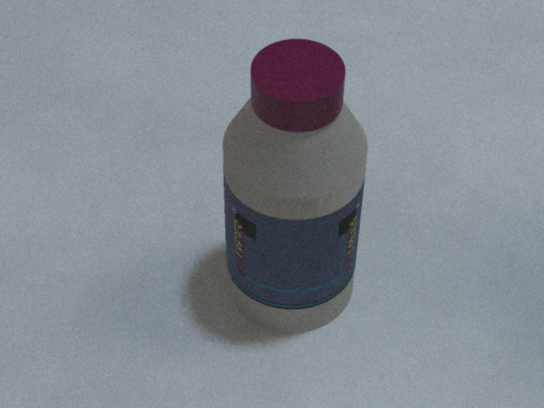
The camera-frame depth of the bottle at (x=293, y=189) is 14.1 inches.
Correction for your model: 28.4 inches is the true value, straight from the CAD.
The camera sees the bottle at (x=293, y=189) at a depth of 28.4 inches.
